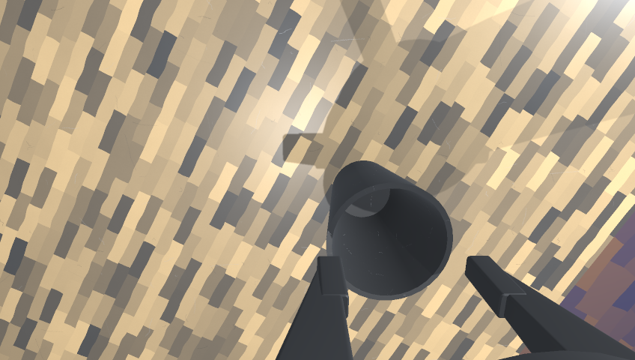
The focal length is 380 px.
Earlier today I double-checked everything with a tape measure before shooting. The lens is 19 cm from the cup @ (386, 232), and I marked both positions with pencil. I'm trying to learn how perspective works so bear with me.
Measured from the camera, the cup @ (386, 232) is 19 cm away.
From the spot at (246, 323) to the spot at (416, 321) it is 10.3 cm.
